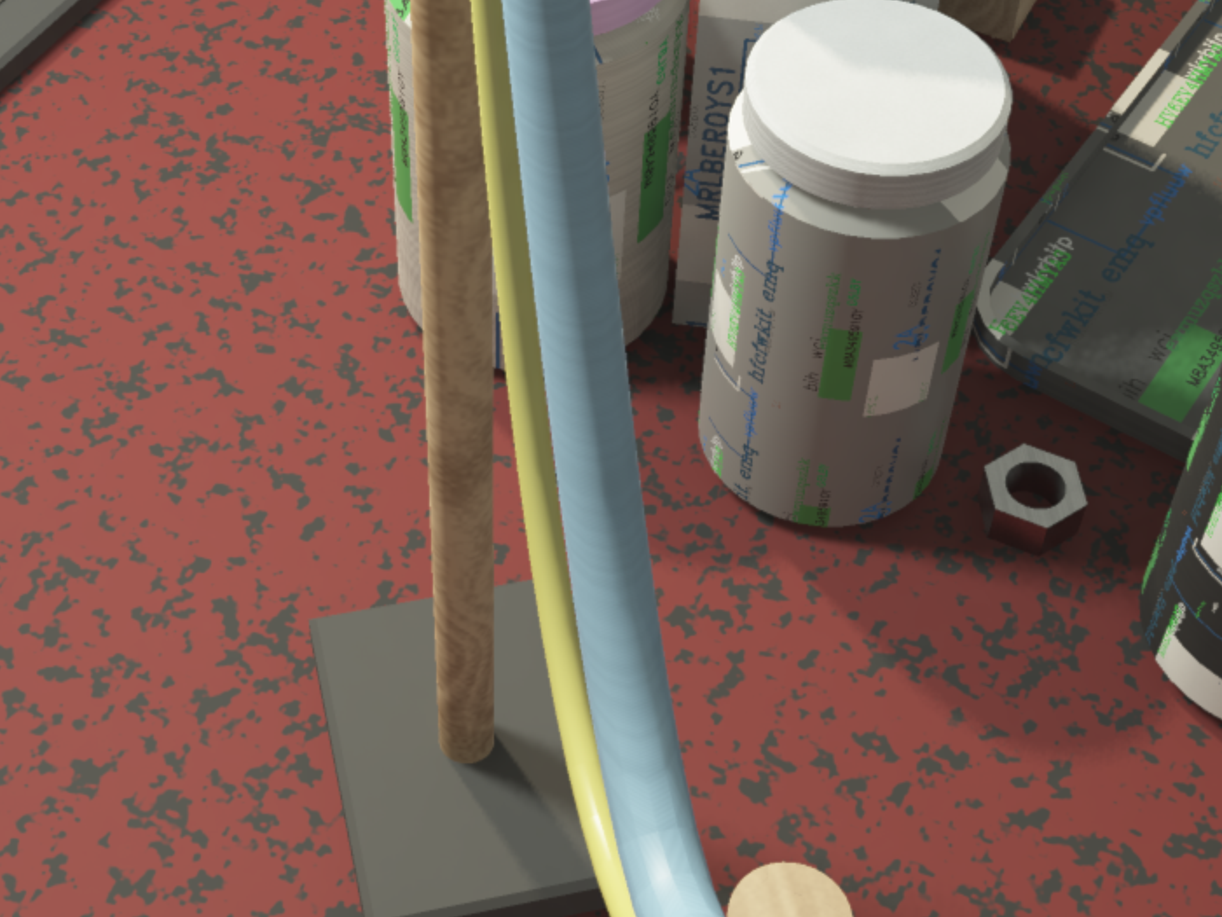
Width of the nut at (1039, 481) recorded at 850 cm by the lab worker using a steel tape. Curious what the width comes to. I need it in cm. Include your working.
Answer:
850 cm can't be right, so I'll go by the picture.
Depth ≈ 60.7 cm
Opposite edges: (981, 482), (1081, 518)
Apparent span = √((1081 - 981)² + (518 - 482)²) = 106 px
Focal length ≈ 2200 px
Real span = depth · apparent span / focal length = 60.7 · 106 / 2200 = 2.9 cm
